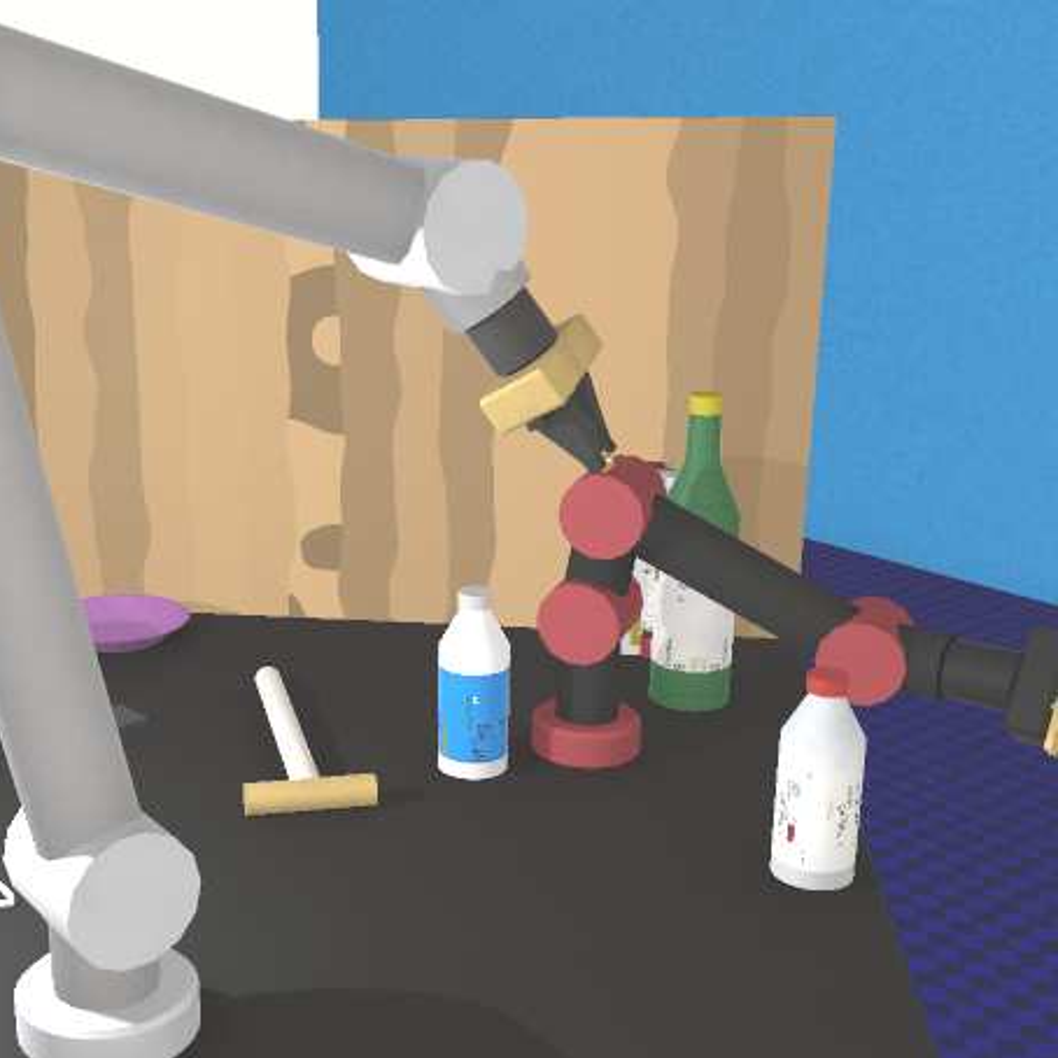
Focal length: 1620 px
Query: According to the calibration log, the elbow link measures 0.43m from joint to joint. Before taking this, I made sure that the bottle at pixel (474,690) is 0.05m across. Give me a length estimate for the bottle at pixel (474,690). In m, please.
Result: 0.14
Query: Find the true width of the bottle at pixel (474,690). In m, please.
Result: 0.05
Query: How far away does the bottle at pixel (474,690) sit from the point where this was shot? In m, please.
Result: 1.16
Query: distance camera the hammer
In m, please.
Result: 1.15
